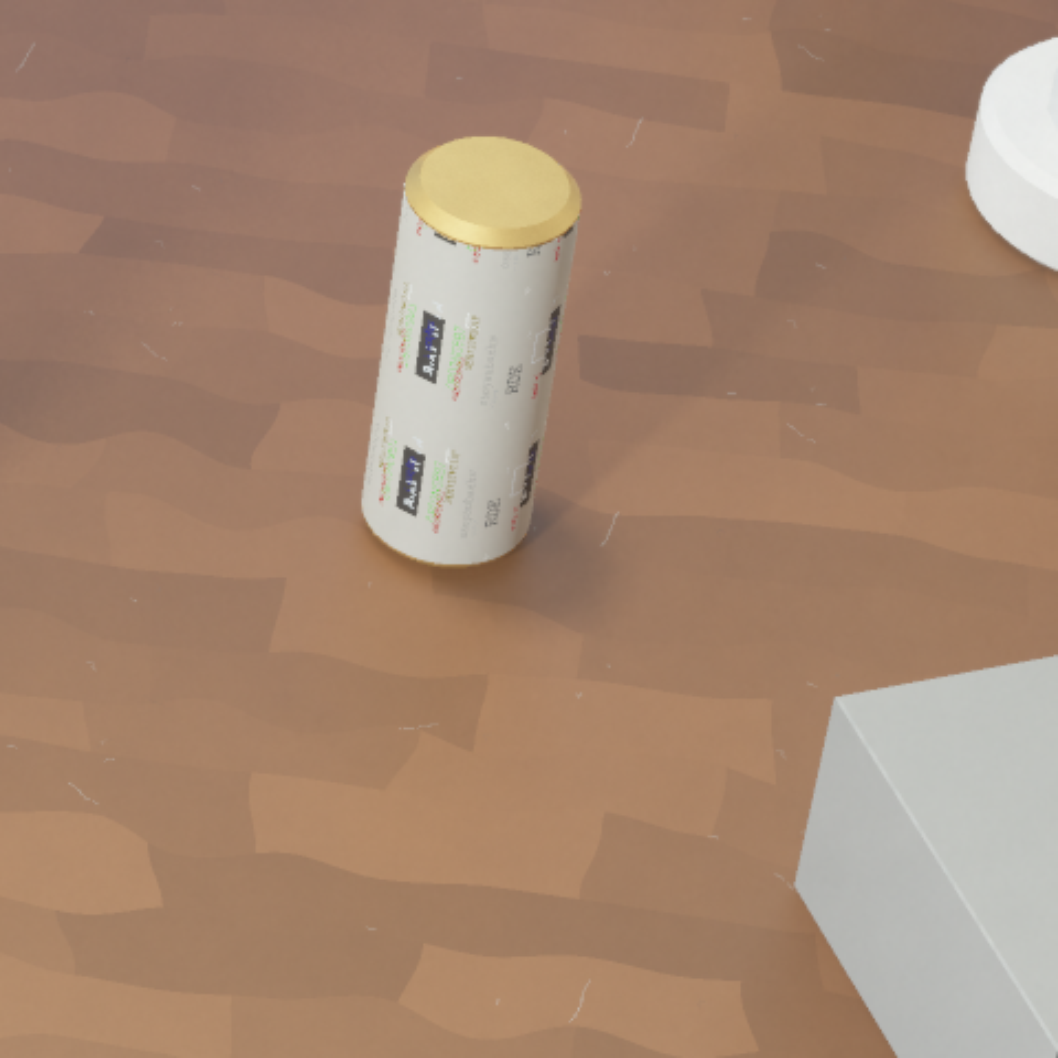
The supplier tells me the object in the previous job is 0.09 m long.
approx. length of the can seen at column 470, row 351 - 0.14 m
